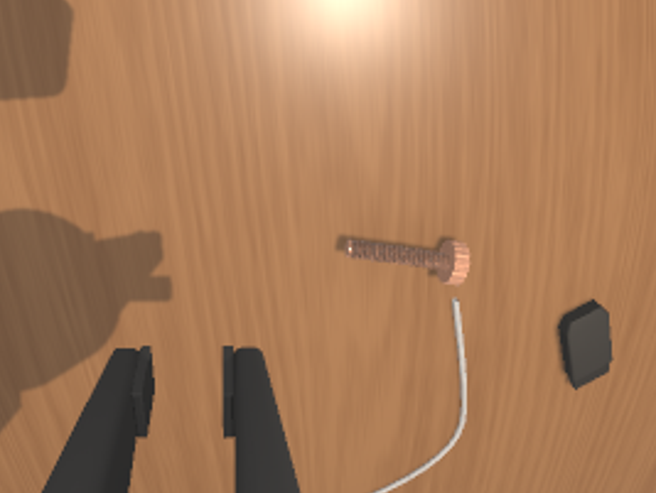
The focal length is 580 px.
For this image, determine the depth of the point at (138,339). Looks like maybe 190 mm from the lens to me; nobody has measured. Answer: I'd estimate 251 mm.
